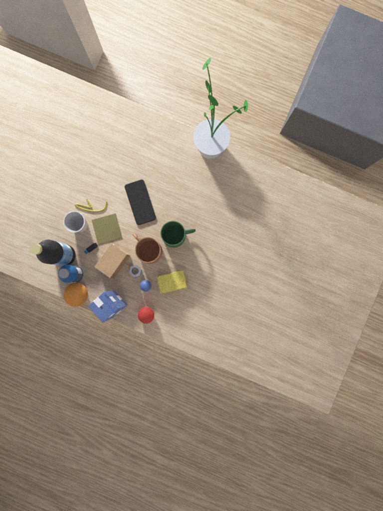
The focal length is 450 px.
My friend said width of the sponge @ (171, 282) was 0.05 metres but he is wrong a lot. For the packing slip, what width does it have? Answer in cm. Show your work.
Depth: about 152.9 cm
Opposite edges: (170, 273), (173, 290)
Apparent span = sqrt((173 - 170)^2 + (290 - 273)^2) = 17 px
Physical span = depth * apparent span / focal length = 152.9 * 17 / 450 = 5.8 cm
